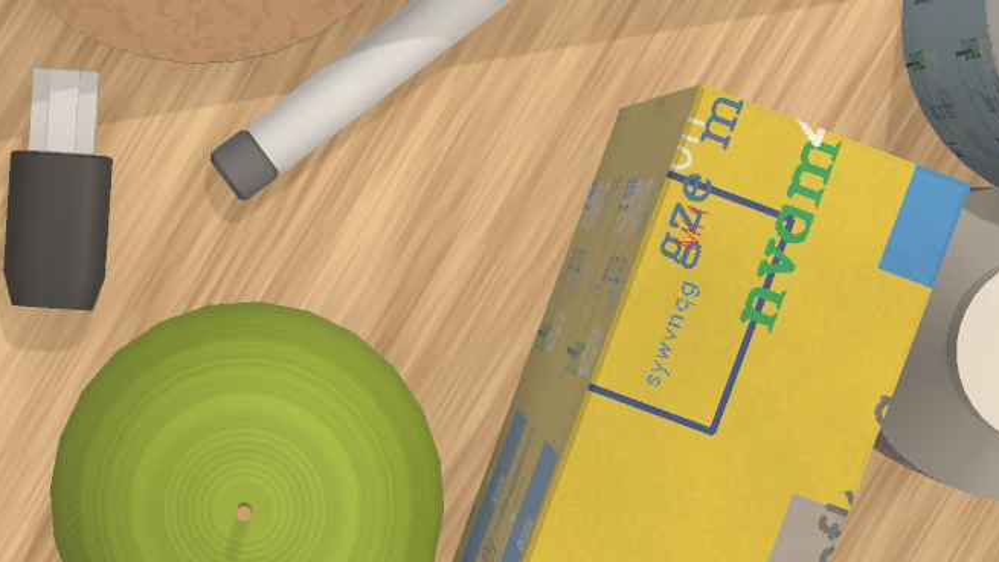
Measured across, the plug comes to 1.8 cm.
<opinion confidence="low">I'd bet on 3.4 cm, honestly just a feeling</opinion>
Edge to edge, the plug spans 1.8 cm.
